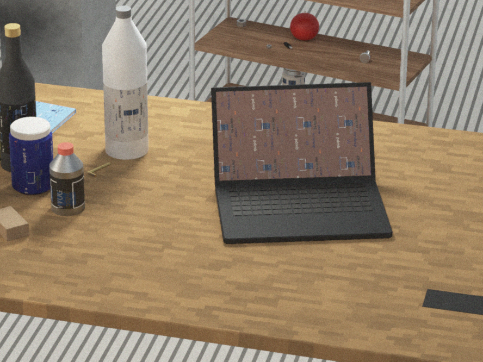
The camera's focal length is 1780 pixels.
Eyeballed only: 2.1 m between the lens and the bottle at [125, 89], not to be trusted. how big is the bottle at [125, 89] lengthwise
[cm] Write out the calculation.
Distance from the camera ≈ 354.0 cm
Opposite edges: (123, 5), (126, 159)
Apparent size = sqrt((126 - 123)^2 + (159 - 5)^2) = 154 px
True size = distance from the camera * apparent size / focal length = 354.0 * 154 / 1780 = 30.6 cm
